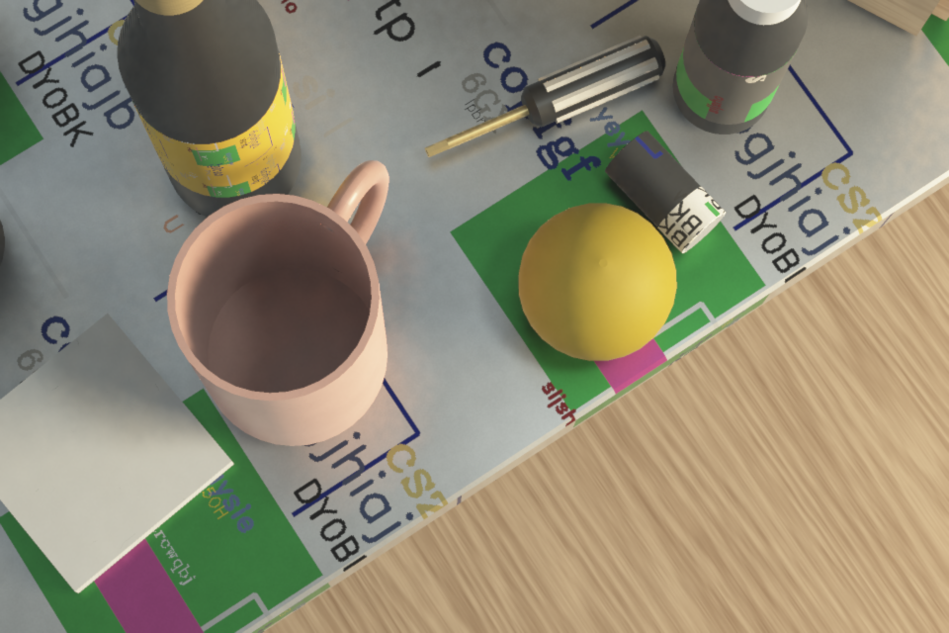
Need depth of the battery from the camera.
86.5 centimeters
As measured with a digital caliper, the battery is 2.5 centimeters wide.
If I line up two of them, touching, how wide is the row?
5 centimeters
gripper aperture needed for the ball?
6.4 centimeters
